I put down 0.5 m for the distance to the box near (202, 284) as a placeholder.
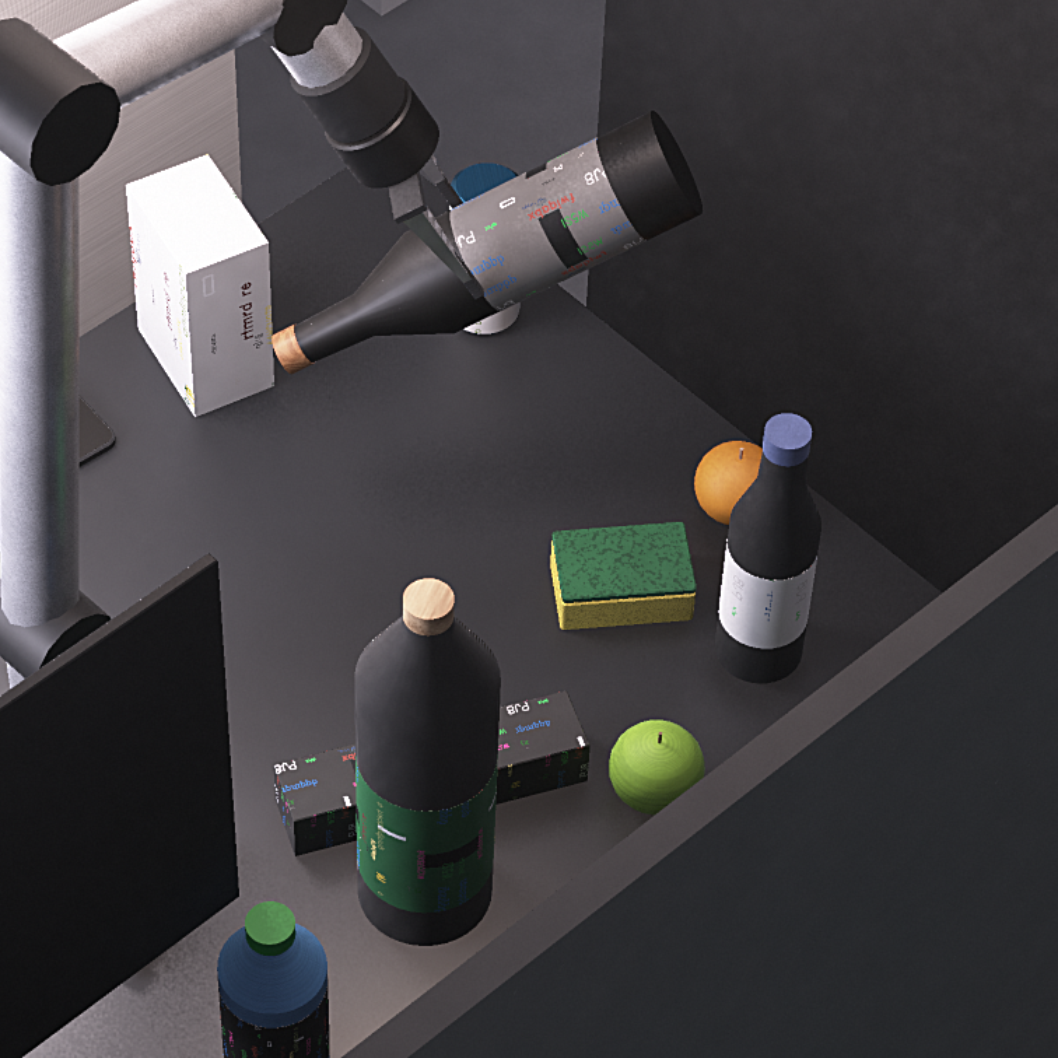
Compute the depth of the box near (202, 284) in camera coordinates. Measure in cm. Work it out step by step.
Real size ≈ 18.4 cm
Endpoints: (192, 160), (213, 409)
Size in the image = √((213 − 192)² + (409 − 160)²) = 250 px
Focal length ≈ 3480 px
Distance from the camera = focal length × real size / size in the image = 3480 × 18.4 / 250 = 256.1 cm
